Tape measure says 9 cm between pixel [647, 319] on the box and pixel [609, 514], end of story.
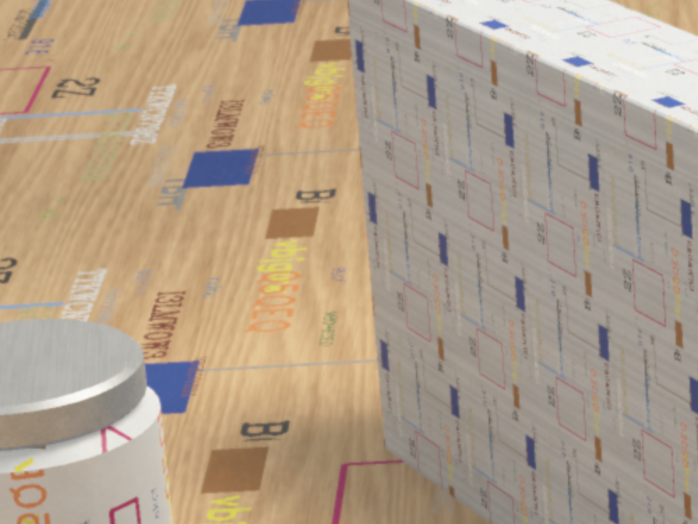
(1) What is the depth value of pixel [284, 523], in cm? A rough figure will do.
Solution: roughly 128 cm
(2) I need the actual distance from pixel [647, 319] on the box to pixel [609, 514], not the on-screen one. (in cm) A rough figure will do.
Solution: 9 cm
